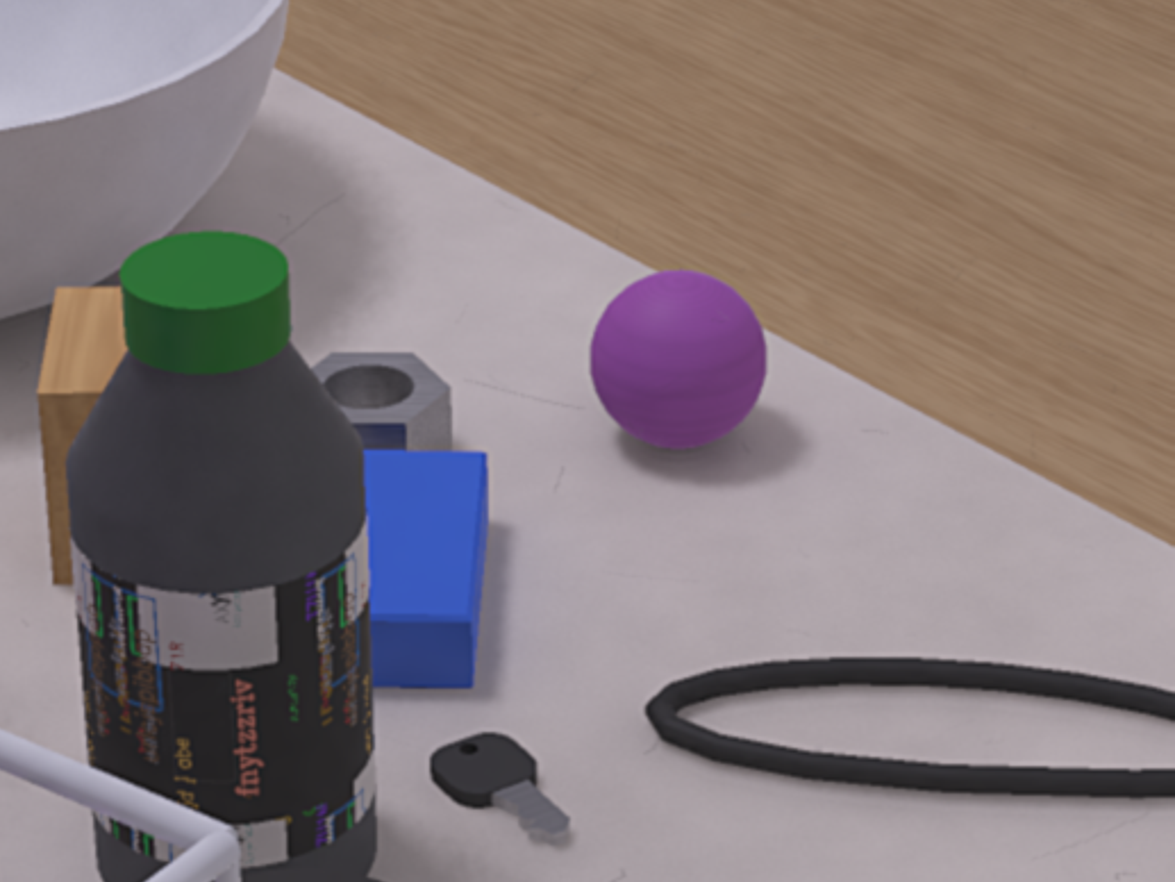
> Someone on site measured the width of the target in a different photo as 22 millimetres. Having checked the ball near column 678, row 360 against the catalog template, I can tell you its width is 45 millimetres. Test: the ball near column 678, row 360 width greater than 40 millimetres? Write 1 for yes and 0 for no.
1
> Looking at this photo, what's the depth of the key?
Depth: 925 millimetres.
